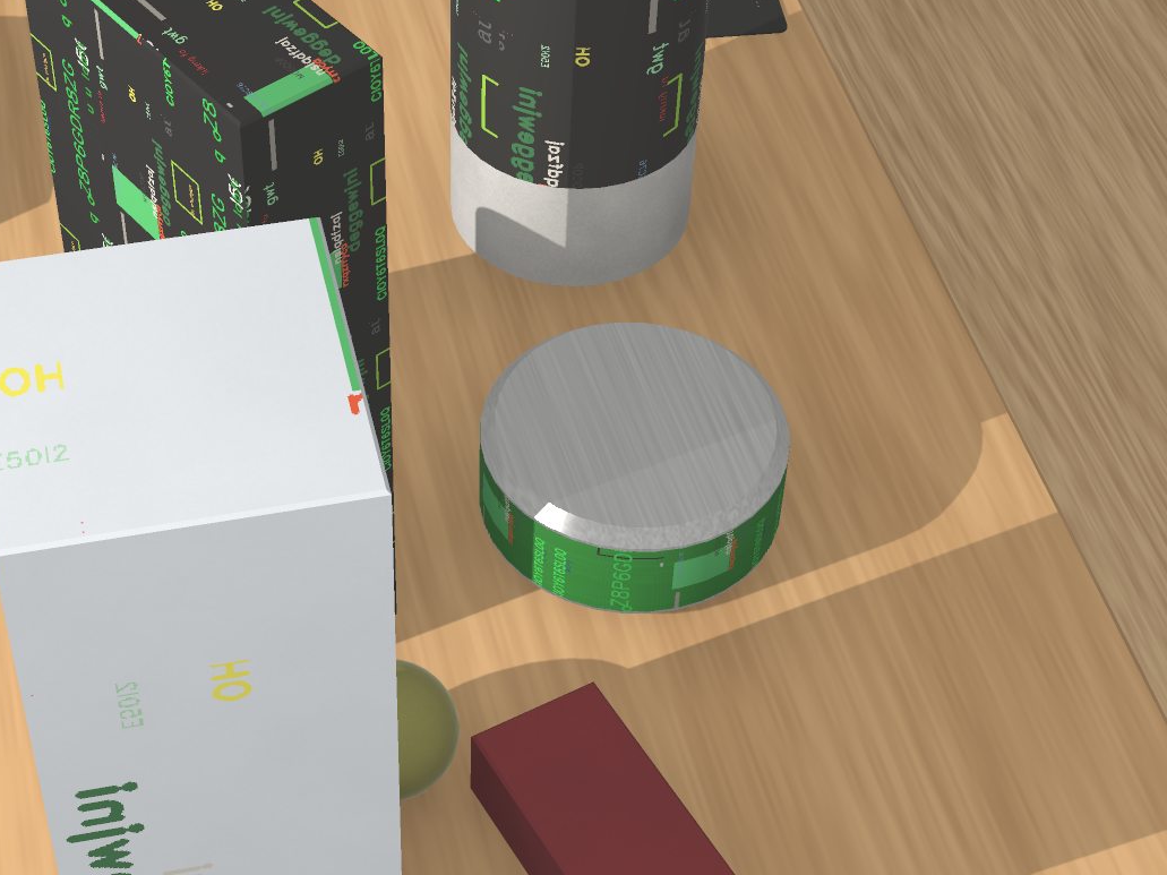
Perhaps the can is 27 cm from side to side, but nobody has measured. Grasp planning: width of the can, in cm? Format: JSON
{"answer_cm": 8.2}

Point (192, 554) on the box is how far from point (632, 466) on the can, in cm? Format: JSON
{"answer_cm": 25.3}

